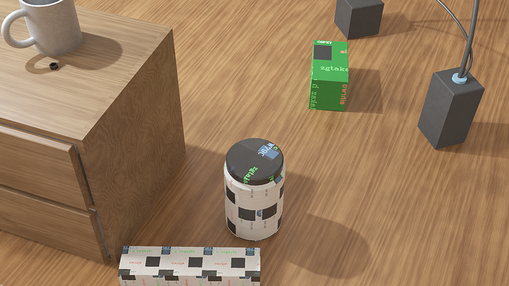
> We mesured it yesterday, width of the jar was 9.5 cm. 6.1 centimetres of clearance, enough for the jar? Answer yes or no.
No
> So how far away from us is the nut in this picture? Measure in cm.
~84.1 centimetres
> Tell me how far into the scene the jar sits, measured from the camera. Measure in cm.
~88.3 centimetres
